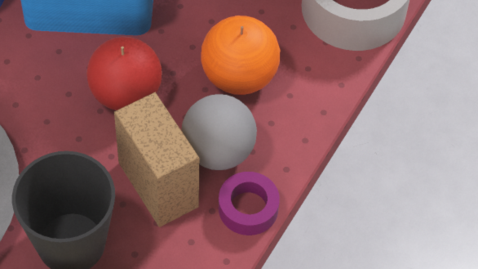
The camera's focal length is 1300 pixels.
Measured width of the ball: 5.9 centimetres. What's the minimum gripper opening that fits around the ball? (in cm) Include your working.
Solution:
Real size ≈ 5.9 cm, as given
Answer: 5.9 cm
